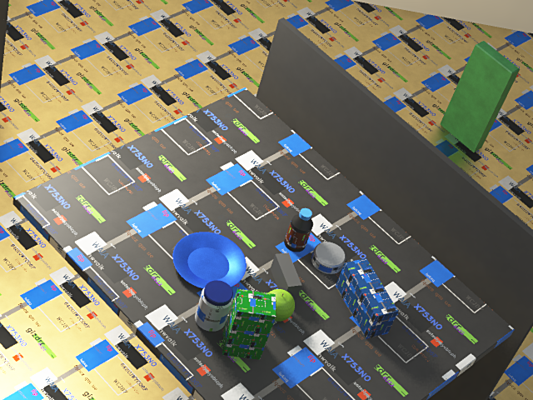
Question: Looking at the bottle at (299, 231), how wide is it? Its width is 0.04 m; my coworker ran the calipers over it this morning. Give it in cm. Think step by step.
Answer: Real size = 4.0 cm (as stated)
Answer: 4.0 cm
